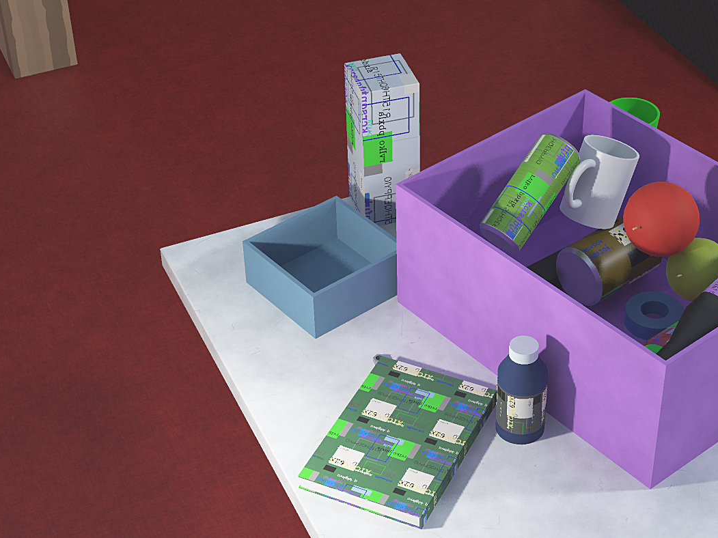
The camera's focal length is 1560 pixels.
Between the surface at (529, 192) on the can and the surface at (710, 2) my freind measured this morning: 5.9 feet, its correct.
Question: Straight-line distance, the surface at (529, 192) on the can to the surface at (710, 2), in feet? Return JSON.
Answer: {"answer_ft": 5.9}

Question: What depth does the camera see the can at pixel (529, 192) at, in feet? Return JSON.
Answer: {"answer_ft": 5.4}

